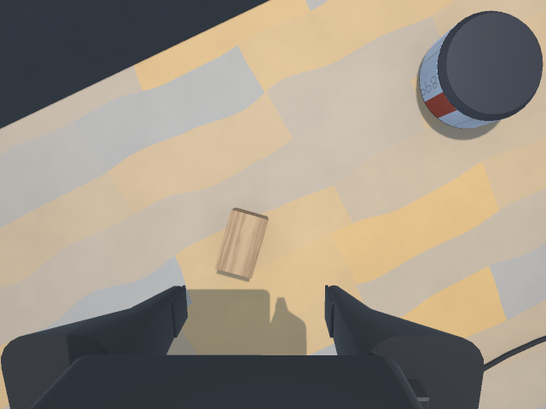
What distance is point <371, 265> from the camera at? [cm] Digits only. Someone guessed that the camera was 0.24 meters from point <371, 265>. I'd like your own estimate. 26.1
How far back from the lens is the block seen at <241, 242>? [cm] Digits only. 22
